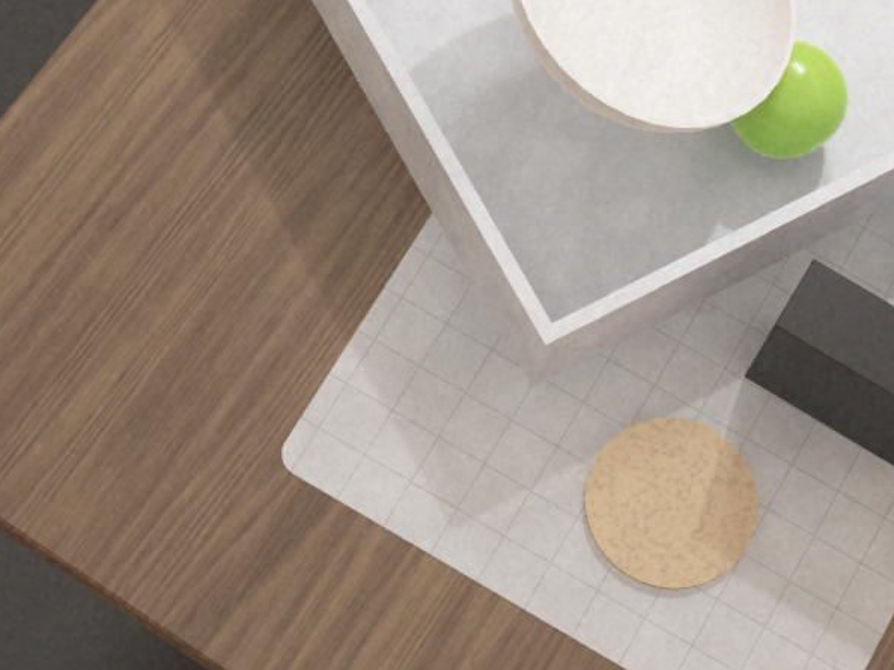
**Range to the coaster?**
1.27 m from the camera.

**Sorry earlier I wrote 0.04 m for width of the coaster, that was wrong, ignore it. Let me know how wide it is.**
It measures about 0.09 m.

